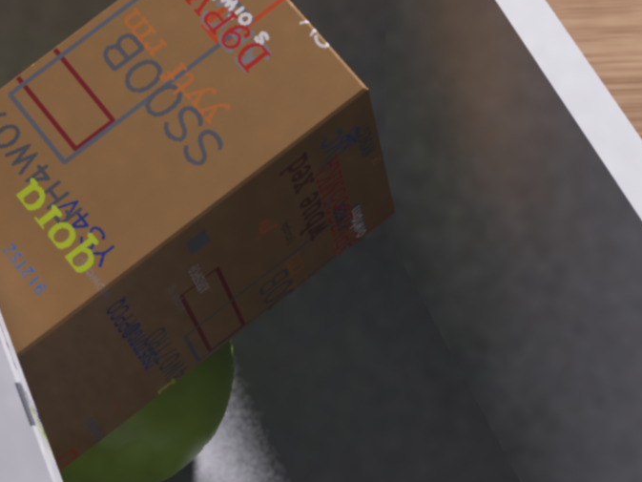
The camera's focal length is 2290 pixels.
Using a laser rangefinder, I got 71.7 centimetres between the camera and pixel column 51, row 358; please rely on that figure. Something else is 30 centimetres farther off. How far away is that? 101.7 centimetres
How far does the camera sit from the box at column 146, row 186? Approximately 71.2 centimetres
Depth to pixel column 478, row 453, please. Approximately 90.1 centimetres
